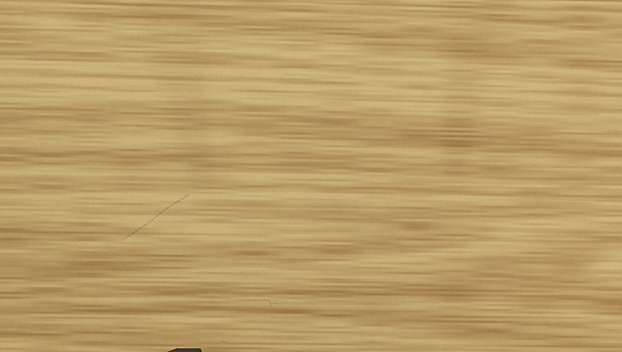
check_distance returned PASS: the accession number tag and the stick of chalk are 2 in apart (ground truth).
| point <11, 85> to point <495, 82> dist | 7 in |
